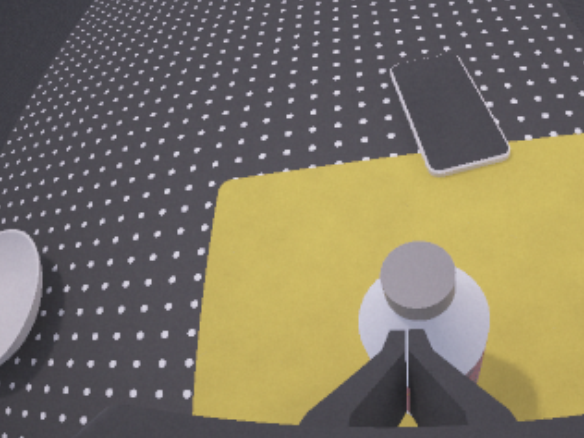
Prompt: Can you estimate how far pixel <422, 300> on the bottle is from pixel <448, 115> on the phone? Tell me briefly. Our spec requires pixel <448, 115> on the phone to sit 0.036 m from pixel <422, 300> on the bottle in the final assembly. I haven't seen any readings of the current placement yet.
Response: Roughly 0.292 m in a straight line.

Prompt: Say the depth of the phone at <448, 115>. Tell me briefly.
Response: Maybe 0.417 m.

